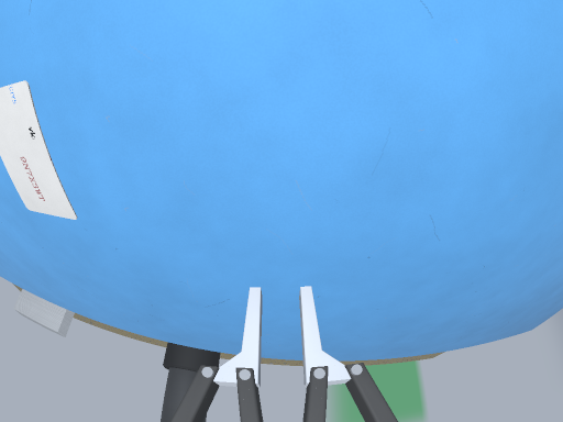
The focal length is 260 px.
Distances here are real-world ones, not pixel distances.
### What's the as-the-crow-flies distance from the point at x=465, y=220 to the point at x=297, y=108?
I'd say 10.5 cm.

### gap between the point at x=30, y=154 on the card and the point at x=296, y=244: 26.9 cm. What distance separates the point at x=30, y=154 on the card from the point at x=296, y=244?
I'll go with the given 26.9 cm.

